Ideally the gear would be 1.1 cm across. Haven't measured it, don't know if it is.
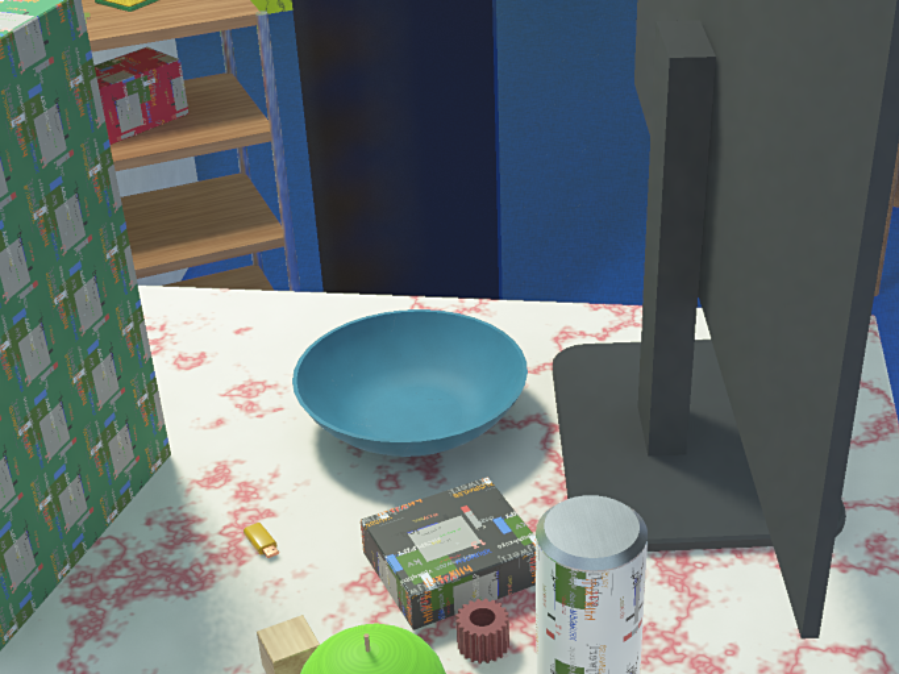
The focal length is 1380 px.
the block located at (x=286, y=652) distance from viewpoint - 73.3 cm
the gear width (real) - 2.8 cm
